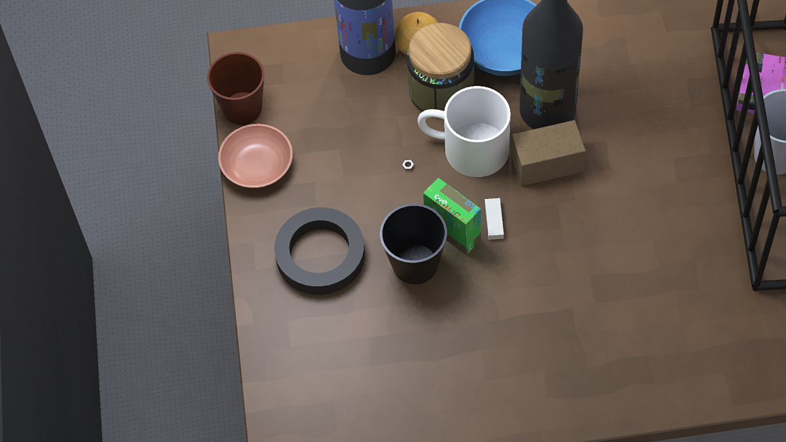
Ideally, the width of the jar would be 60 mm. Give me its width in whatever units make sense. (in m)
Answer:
0.09
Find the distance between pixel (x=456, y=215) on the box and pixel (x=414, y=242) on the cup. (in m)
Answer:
0.09
